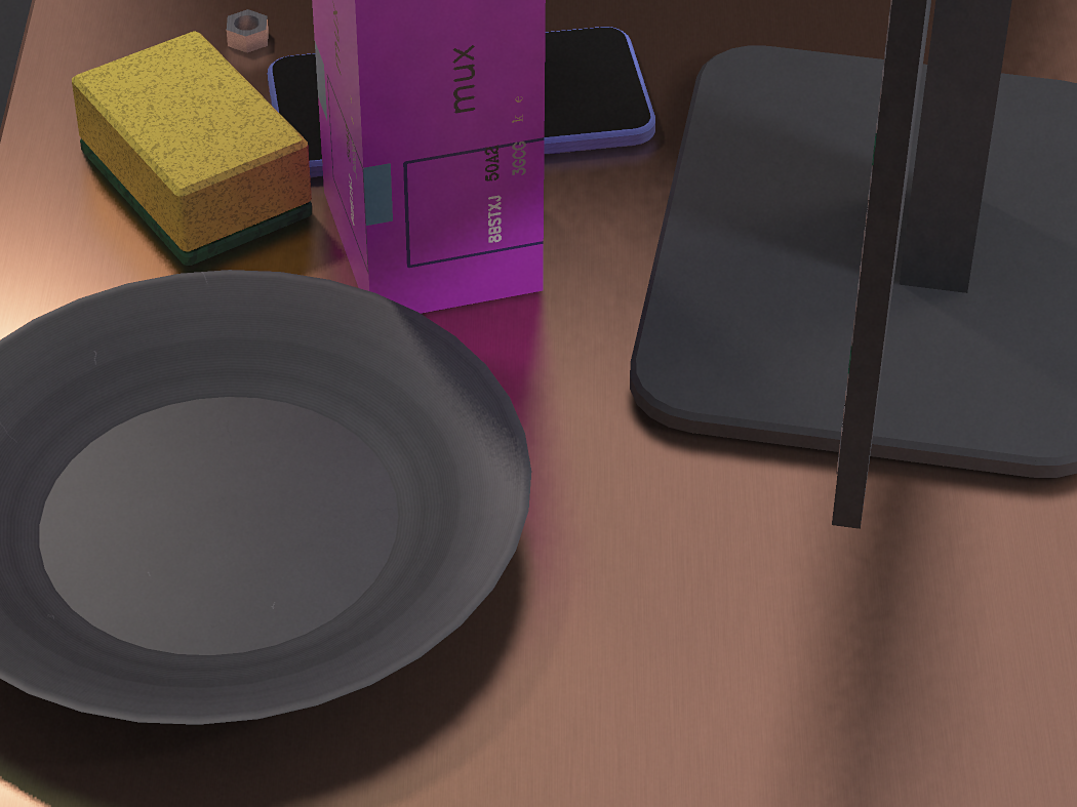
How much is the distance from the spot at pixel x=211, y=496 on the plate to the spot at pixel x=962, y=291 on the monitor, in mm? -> Straight line: 283mm.
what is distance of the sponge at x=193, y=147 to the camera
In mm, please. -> 1009mm.
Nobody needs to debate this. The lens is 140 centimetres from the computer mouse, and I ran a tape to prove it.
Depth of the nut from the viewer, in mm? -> Approximately 1107mm.
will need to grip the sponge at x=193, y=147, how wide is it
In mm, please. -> Close to 64mm.
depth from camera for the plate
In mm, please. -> The depth is 925mm.
